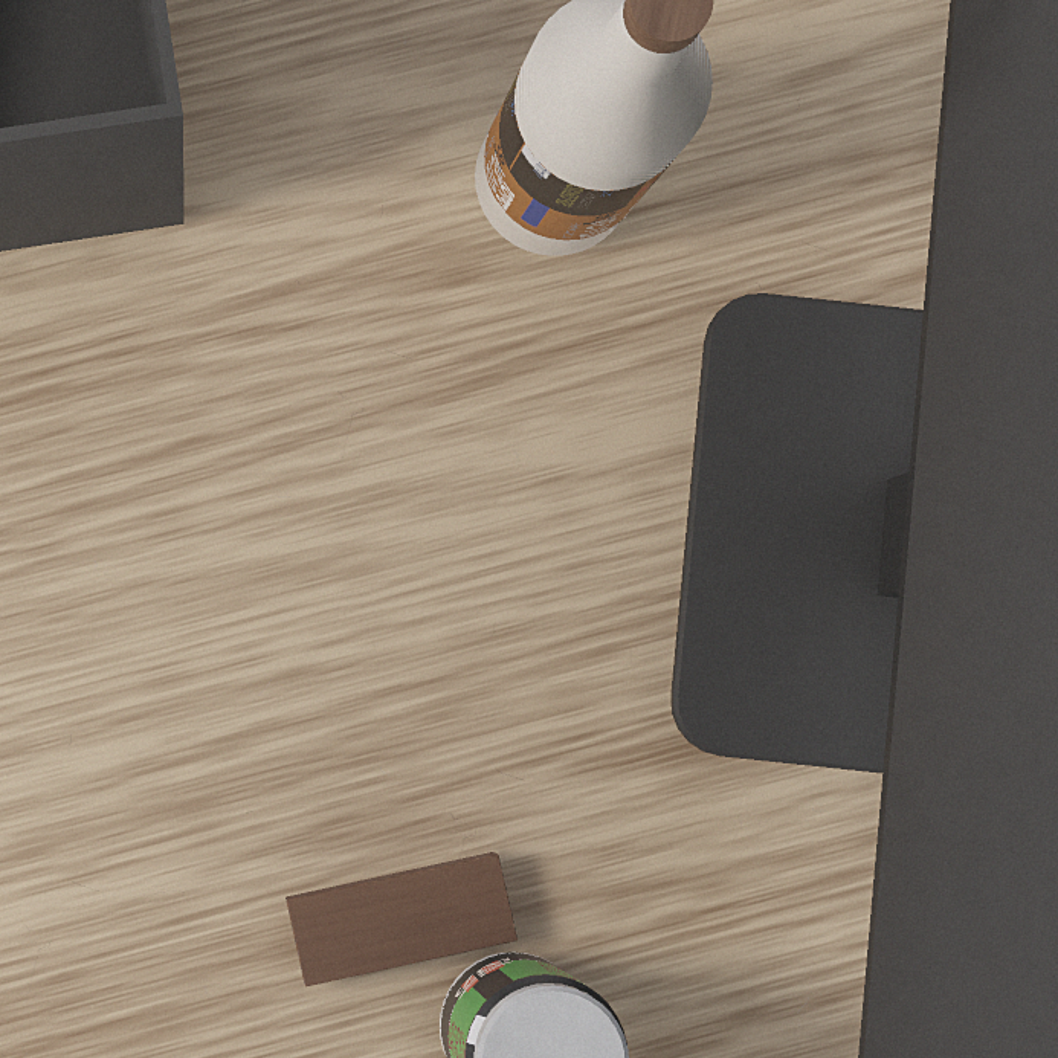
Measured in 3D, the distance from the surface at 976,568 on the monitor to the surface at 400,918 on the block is 12.4 inches.
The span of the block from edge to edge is 1.6 inches.
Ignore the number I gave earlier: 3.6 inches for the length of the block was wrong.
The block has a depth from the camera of 46.8 inches.
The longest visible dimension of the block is 3.9 inches.
